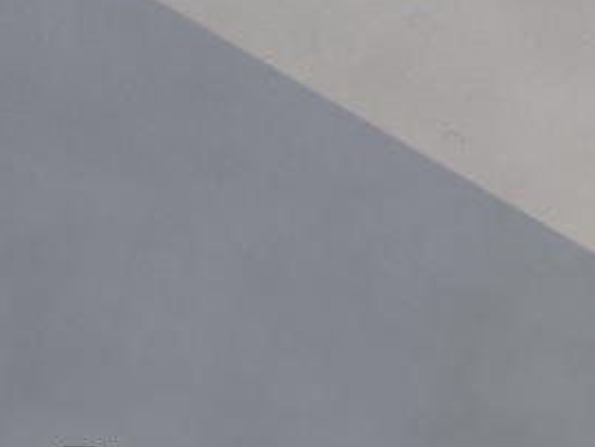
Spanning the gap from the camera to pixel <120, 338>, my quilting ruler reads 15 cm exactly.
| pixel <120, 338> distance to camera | 15 cm |
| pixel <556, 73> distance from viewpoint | 13 cm |
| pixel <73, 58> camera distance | 13 cm |
